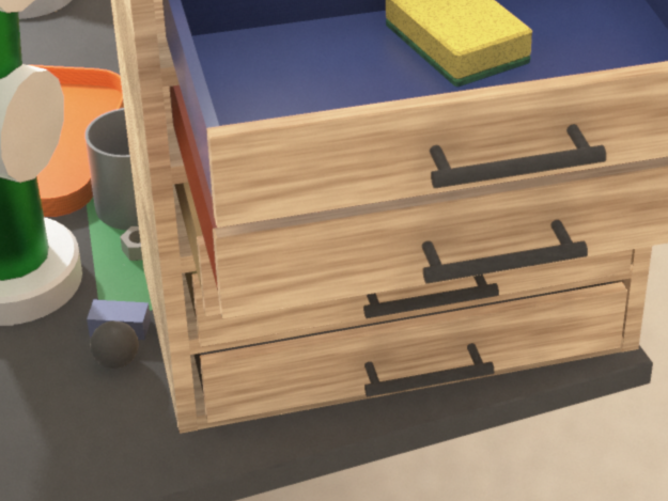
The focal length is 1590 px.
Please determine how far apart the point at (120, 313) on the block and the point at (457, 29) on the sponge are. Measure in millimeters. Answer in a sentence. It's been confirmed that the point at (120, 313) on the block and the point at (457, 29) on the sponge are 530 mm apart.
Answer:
It comes to 530 mm.
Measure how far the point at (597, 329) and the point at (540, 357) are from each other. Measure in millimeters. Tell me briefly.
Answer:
61 mm
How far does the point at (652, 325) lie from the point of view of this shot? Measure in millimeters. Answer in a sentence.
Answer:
The camera is 2574 mm from the point at (652, 325).
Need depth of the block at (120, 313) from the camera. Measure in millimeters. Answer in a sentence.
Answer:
The depth is 1565 mm.
